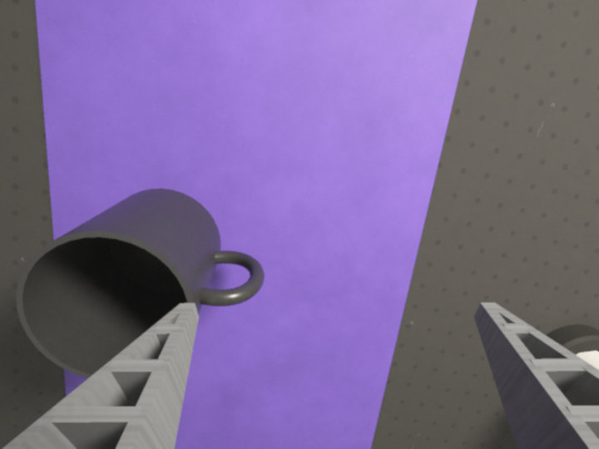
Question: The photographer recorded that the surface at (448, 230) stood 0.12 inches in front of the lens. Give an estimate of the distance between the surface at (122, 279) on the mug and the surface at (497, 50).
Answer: 13.3 inches

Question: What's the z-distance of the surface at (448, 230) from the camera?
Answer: I think there's been a mix-up: it looks like 12 inches, not 0.12 inches.

